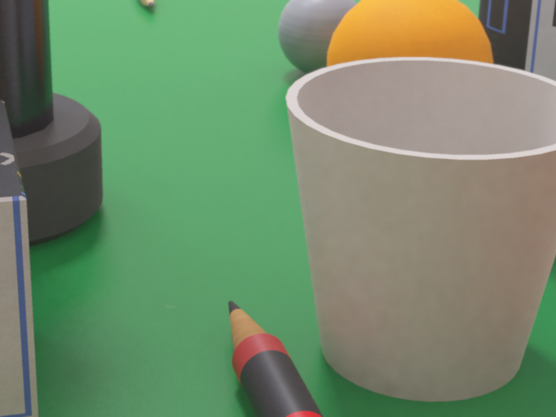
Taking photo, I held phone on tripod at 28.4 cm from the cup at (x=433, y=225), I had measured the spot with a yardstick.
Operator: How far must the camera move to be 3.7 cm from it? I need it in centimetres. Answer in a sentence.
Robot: That comes to 24.7 cm.
